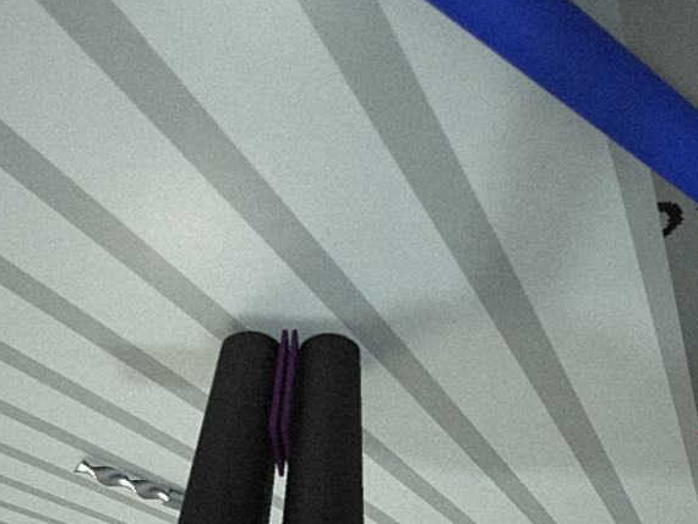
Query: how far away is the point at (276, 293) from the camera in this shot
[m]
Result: 0.091 m.
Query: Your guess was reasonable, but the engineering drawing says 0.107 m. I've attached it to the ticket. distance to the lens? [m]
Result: 0.107 m.
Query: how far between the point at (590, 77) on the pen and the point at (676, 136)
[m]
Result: 0.018 m.
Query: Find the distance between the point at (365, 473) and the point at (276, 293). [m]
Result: 0.106 m.
